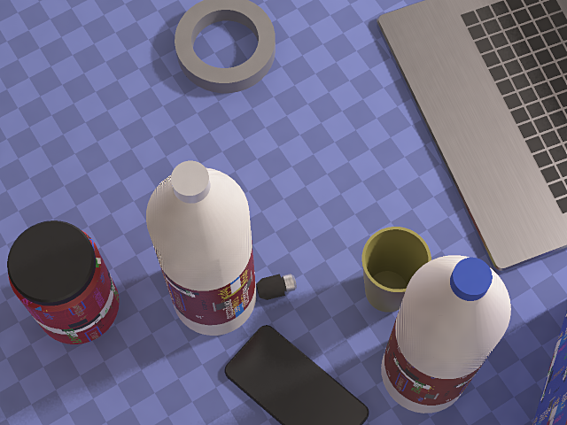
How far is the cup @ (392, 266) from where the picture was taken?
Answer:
roughly 44.6 in
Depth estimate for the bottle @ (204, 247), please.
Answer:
roughly 35.3 in
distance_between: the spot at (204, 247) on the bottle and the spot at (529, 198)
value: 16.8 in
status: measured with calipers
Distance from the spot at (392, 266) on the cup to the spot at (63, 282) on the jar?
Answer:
roughly 13.5 in
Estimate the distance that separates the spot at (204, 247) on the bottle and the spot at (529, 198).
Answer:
16.8 in
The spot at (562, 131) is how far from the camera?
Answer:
roughly 46.9 in
